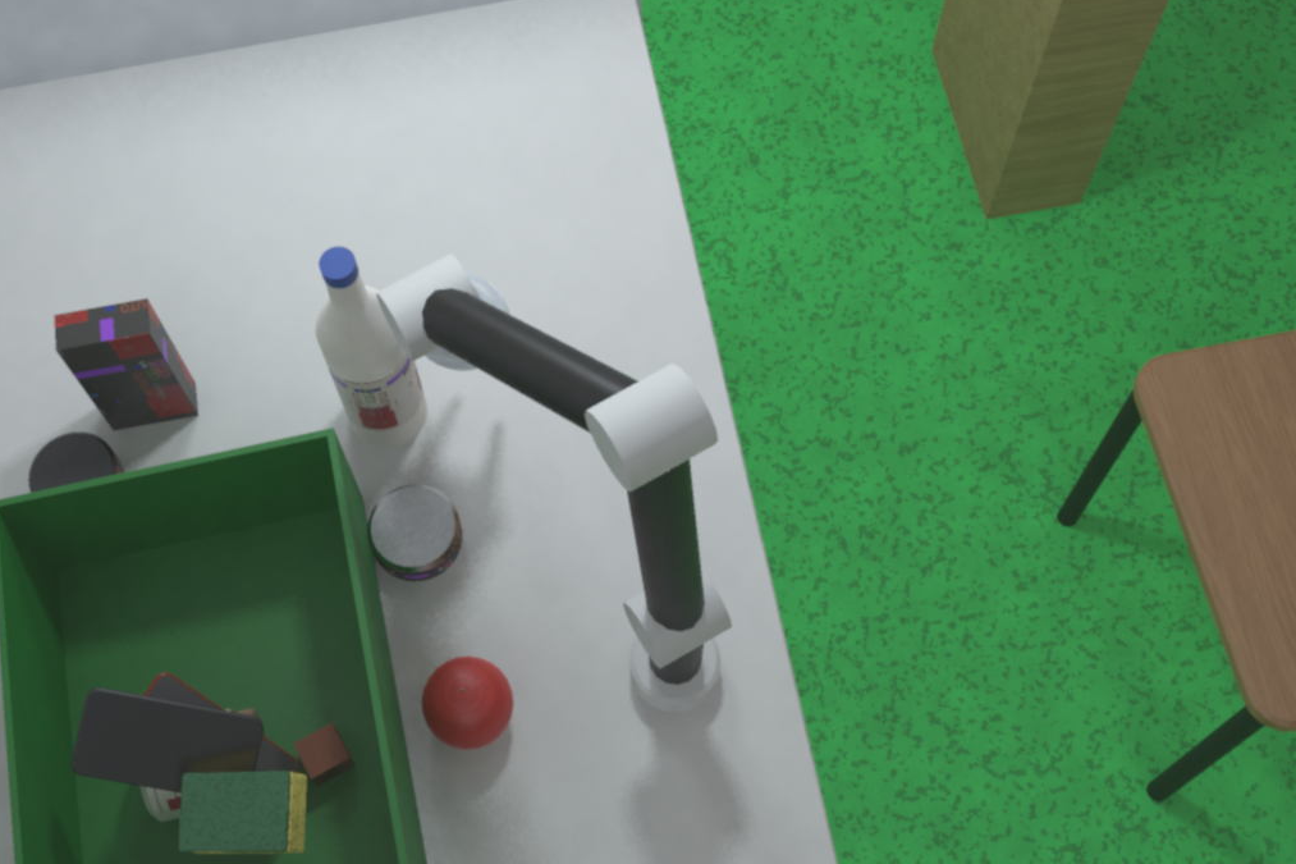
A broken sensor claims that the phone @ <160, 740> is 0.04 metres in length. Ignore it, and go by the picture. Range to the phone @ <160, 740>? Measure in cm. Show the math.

Actual span ≈ 14.5 cm
Opposite edges: (78, 729), (256, 761)
Apparent span = √((256 − 78)² + (761 − 729)²) = 181 px
Focal length ≈ 1730 px
Distance = focal length × actual span / apparent span = 1730 × 14.5 / 181 = 138.6 cm
